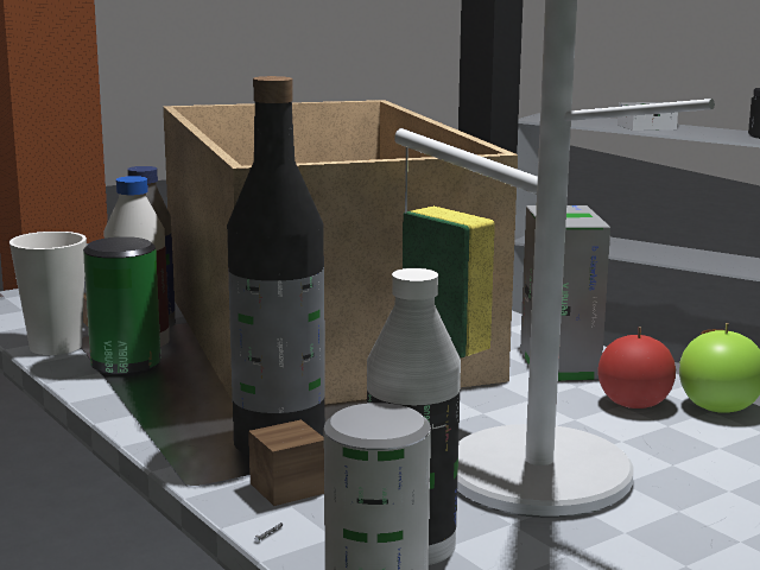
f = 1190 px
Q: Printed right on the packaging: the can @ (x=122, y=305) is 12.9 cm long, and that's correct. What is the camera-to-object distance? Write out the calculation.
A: True size ≈ 12.9 cm (from the question)
Edges: (118, 238), (127, 374)
Size in pixels = sqrt((127 - 118)^2 + (374 - 238)^2) = 136 px
Distance from the camera = focal length * true size / size in pixels = 1190 * 12.9 / 136 = 112.9 cm
